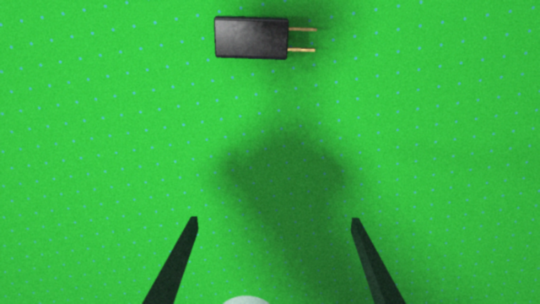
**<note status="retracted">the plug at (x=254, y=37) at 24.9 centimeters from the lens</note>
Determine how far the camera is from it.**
~20.8 centimeters

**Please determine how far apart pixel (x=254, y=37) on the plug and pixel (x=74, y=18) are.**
~12.2 centimeters

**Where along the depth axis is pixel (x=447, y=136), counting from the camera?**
~25.4 centimeters

